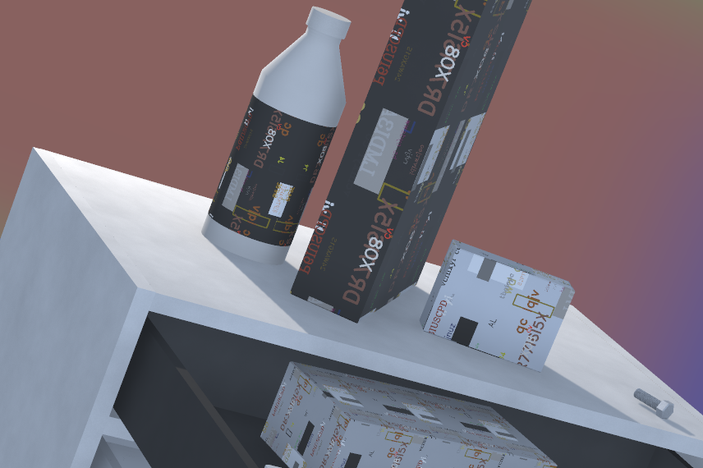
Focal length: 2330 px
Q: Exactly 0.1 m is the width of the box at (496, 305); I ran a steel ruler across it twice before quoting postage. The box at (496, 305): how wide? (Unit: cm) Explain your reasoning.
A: Physical size = 10.0 cm (your figure)
No estimate is needed, so the answer is 10.0 cm.
